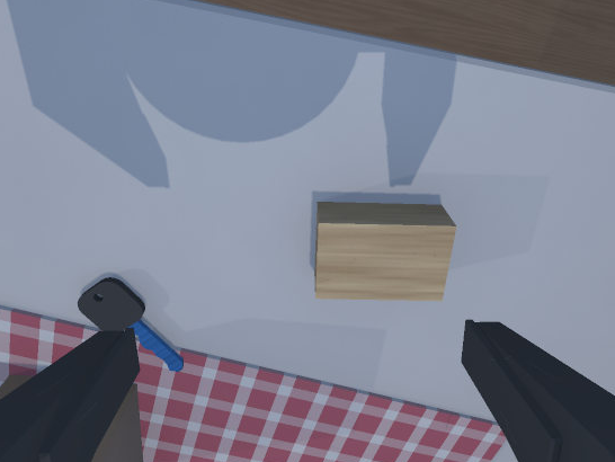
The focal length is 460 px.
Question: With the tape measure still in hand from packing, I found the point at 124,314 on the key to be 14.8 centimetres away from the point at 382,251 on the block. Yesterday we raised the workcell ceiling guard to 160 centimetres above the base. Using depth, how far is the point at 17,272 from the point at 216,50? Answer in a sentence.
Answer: Measured in 3D, the distance from the point at 17,272 to the point at 216,50 is 16.5 centimetres.

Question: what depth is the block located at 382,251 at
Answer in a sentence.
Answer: Measured from the camera, the block located at 382,251 is 21.8 centimetres away.

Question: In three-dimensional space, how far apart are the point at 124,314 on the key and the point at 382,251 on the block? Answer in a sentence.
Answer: Between the point at 124,314 on the key and the point at 382,251 on the block, the distance is 14.8 centimetres.

